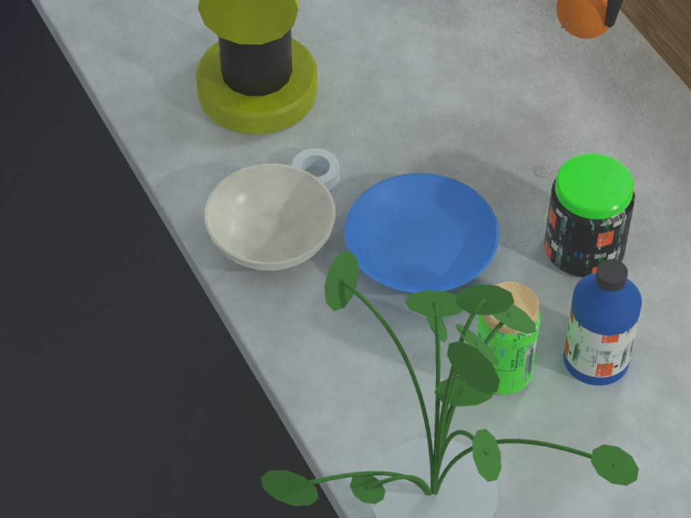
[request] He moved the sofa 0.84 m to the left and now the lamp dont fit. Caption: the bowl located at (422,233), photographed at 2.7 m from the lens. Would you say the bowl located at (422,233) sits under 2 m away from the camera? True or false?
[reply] false
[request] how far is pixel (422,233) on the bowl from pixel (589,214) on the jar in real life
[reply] roughly 0.3 m
